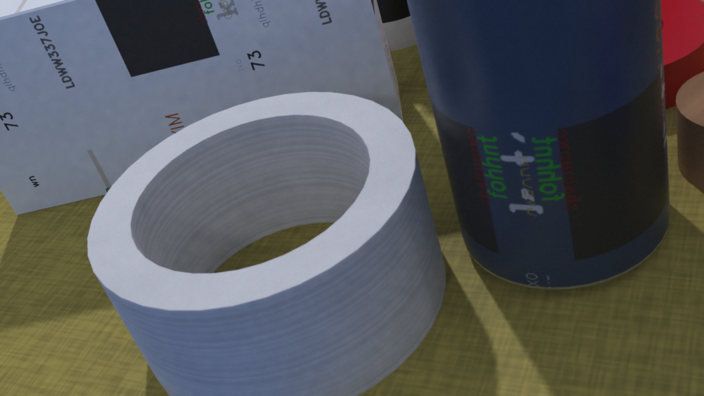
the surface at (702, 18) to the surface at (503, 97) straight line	0.148 m
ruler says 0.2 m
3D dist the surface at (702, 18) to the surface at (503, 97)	0.2 m
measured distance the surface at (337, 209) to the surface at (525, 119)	0.143 m
